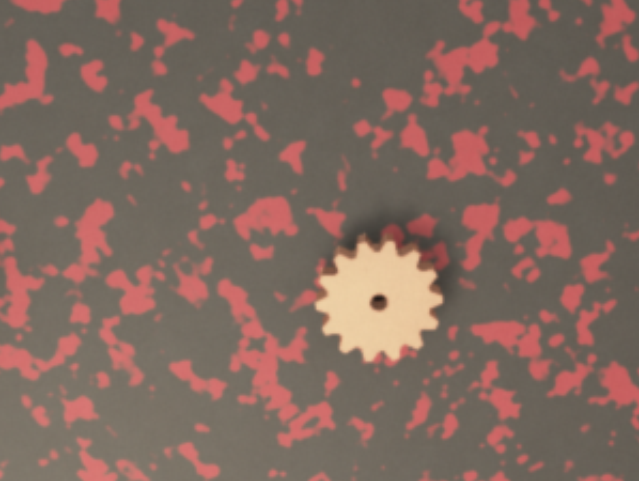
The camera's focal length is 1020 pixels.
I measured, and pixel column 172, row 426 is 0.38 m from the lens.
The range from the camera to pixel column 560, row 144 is 0.352 m.
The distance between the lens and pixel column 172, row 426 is 0.38 m.
